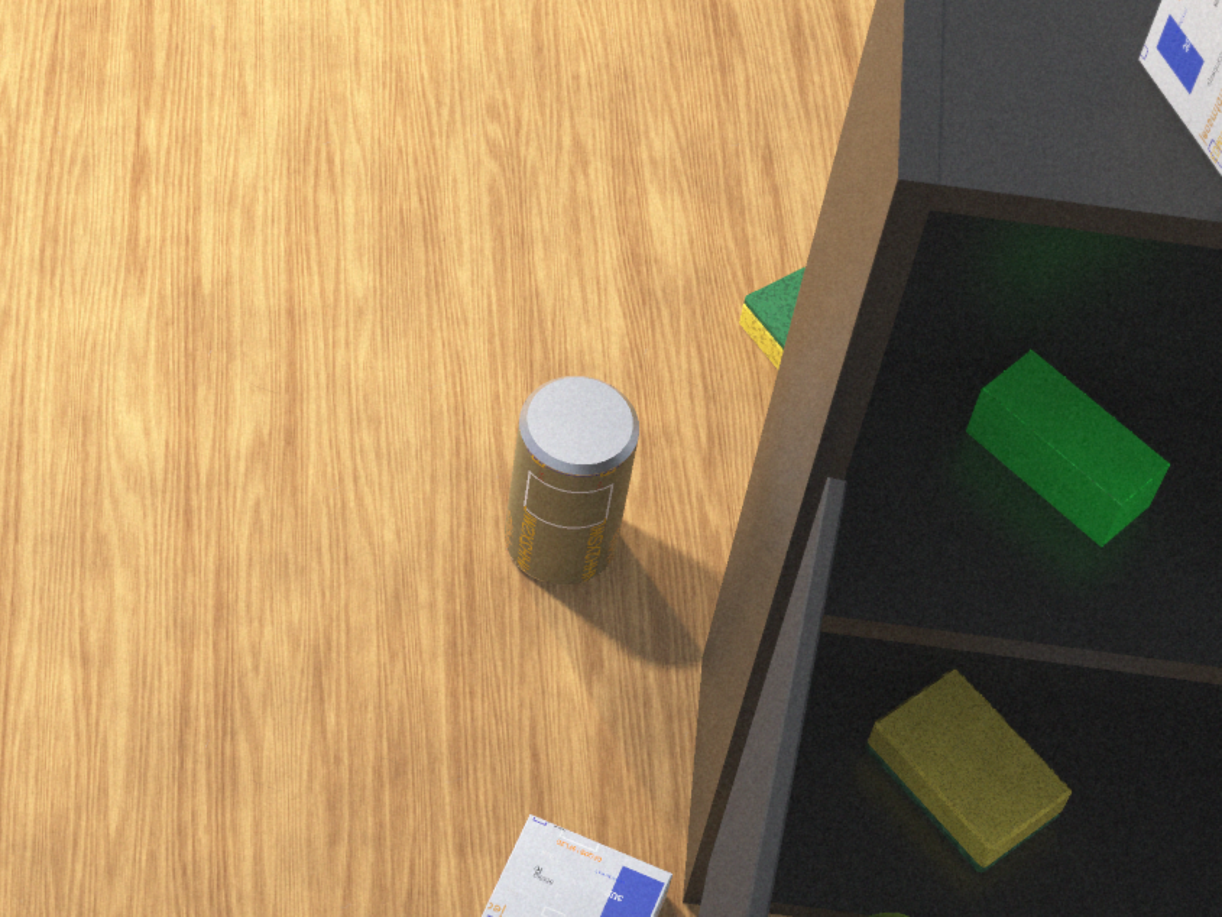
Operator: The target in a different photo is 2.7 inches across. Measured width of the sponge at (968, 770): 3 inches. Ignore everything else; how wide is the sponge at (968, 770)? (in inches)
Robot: 3 inches
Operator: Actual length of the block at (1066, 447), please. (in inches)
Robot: 3.9 inches
